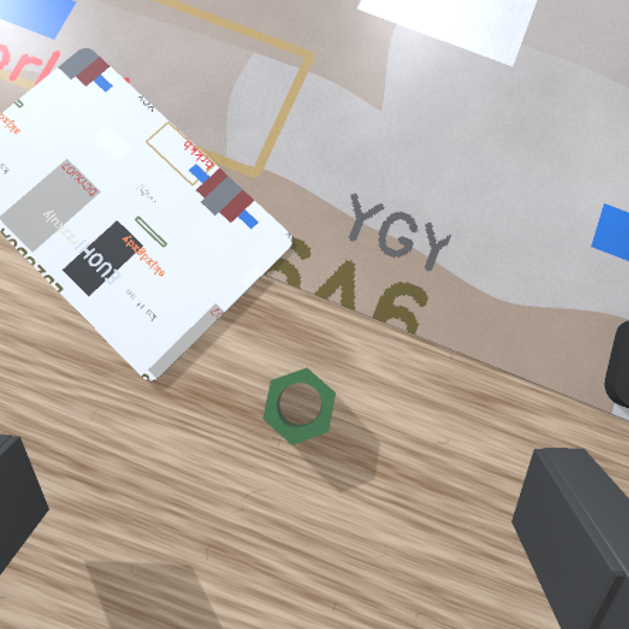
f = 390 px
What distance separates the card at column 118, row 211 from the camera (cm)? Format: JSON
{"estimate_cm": 10.8}

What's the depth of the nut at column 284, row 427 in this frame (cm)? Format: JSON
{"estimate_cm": 9.3}

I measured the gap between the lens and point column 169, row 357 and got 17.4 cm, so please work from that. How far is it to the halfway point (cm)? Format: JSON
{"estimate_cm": 8.7}

